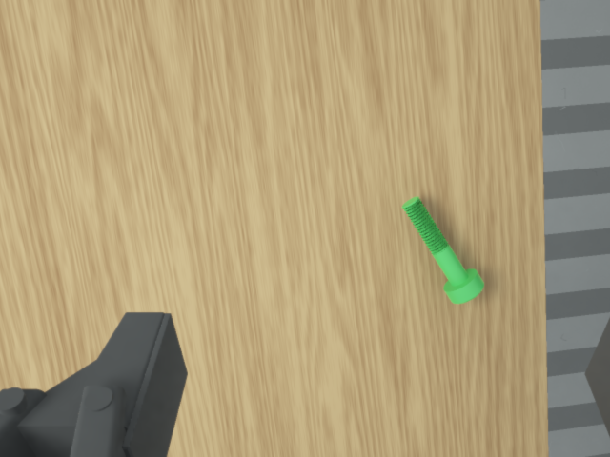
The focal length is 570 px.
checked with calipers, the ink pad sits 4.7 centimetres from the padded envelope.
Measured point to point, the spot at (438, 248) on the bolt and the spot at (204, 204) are 11.6 centimetres apart.
